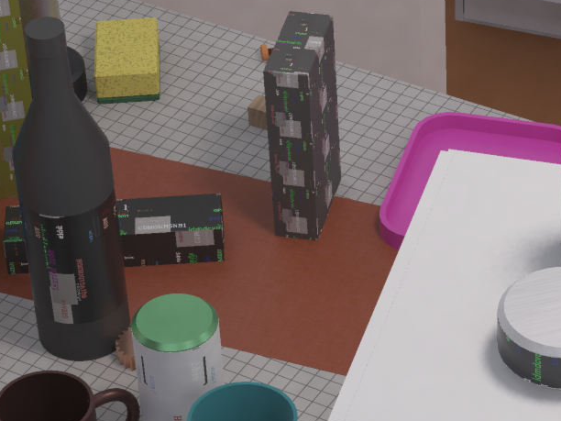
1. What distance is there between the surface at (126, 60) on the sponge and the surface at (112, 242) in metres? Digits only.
0.36
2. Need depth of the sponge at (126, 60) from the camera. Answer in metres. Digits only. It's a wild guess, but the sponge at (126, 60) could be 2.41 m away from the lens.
2.46
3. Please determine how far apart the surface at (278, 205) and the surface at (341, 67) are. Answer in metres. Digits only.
0.25
